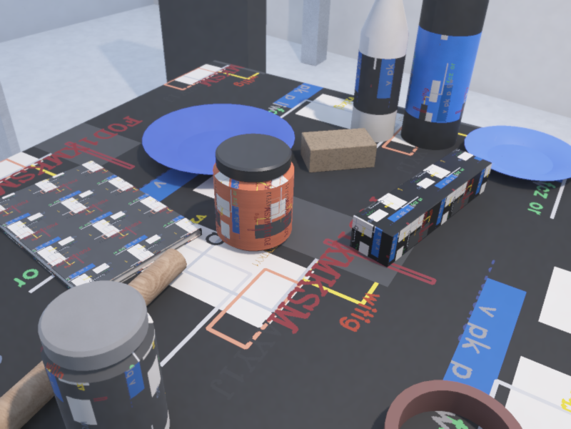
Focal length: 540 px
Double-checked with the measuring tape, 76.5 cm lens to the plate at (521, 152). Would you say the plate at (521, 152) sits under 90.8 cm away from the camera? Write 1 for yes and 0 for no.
1
